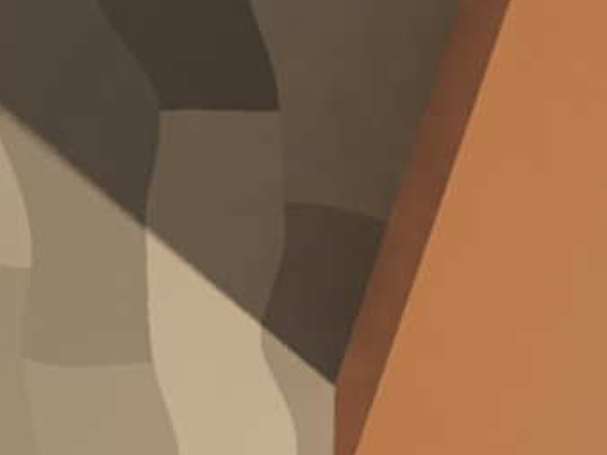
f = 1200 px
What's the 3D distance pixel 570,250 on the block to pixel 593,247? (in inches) I get 0.1 inches.
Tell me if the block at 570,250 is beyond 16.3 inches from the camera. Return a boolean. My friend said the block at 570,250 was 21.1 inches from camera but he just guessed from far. False.
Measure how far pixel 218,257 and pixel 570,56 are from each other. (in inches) The distance is about 2.8 inches.
